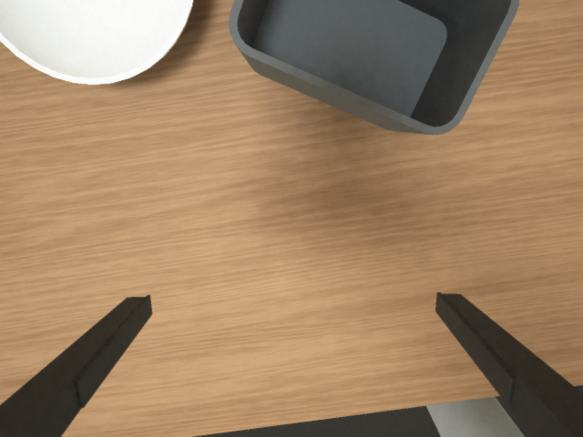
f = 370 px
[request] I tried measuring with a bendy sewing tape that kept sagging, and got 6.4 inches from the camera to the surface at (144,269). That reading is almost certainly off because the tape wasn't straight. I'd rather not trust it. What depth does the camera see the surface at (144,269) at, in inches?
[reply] The depth is 10.3 inches.
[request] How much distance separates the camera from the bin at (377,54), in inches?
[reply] I'd say 8.8 inches.
